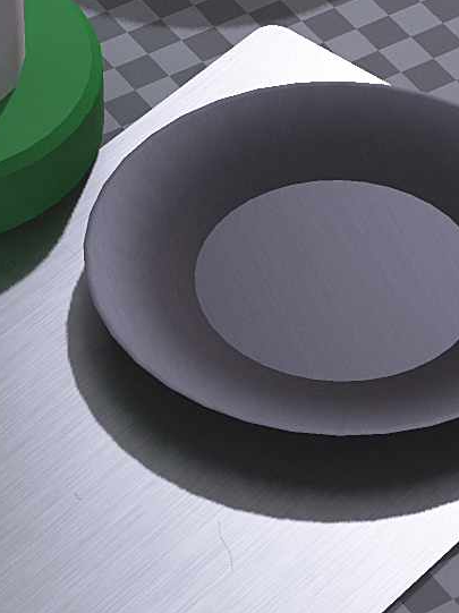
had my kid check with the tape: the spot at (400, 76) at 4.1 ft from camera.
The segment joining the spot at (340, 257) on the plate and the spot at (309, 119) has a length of 0.2 ft.
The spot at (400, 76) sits 4.1 ft from the camera.
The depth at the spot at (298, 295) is 3.8 ft.
